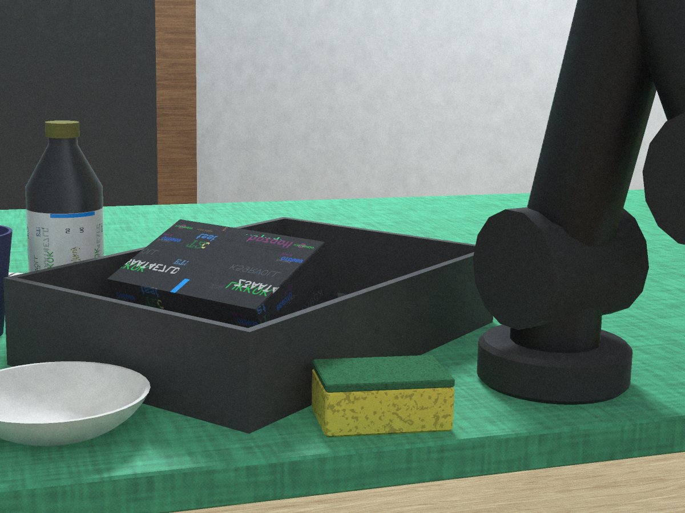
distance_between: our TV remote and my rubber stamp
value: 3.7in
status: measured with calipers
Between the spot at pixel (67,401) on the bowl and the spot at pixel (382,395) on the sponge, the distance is 9.3in.
